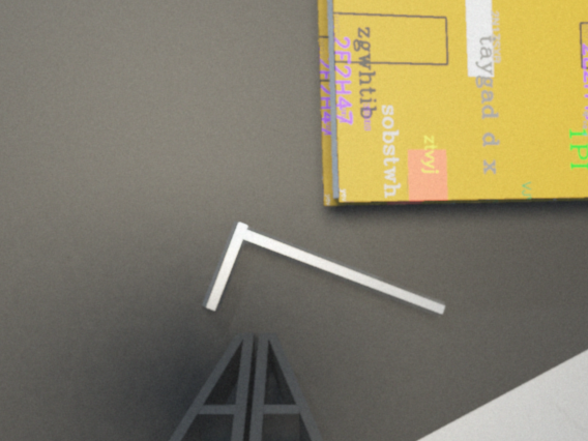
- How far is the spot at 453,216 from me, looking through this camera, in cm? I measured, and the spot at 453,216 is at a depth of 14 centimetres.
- It's 14 cm.
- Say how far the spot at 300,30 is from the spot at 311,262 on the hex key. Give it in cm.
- It comes to 5 cm.
